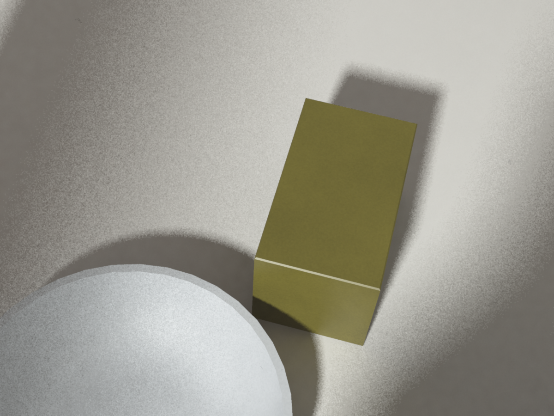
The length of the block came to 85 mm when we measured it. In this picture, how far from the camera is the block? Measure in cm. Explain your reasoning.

Physical span = 8.5 cm (given)
Edge pixels: (304, 330), (356, 109)
Apparent span = sqrt((356 - 304)^2 + (330 - 109)^2) = 227 px
Focal length: about 870 px
Depth = focal length * physical span / apparent span = 870 * 8.5 / 227 = 32.6 cm
